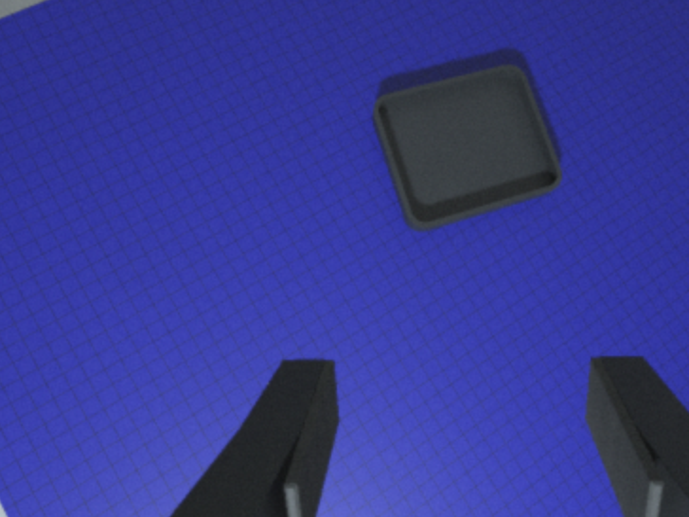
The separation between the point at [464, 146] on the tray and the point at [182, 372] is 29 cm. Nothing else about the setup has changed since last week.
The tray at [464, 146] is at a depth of 46 cm.
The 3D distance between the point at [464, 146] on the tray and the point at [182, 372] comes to 29 cm.
